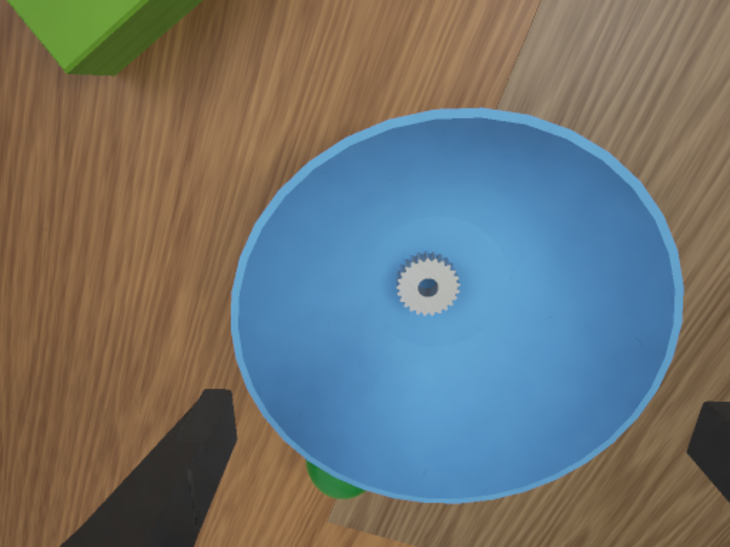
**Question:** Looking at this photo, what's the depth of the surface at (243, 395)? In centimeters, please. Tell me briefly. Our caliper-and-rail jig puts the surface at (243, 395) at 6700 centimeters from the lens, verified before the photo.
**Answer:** That 6700 centimeters doesn't fit this picture. I'd estimate 27 centimeters.

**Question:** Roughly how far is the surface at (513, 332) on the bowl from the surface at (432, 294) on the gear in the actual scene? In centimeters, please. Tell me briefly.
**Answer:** About 5 centimeters.

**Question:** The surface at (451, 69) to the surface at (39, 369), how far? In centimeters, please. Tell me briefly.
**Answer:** About 28.3 centimeters.

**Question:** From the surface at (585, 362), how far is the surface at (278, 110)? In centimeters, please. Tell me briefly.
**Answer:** They're about 18.3 centimeters apart.

